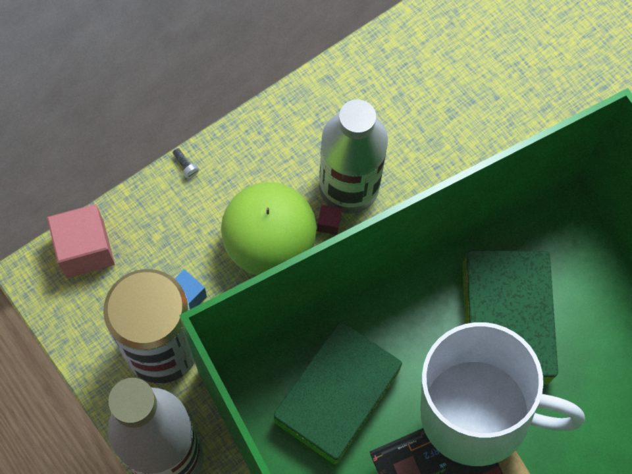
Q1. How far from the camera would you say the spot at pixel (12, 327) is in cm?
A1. 180.1 cm

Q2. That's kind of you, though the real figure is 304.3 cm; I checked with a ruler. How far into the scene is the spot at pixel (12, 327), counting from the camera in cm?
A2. 304.3 cm

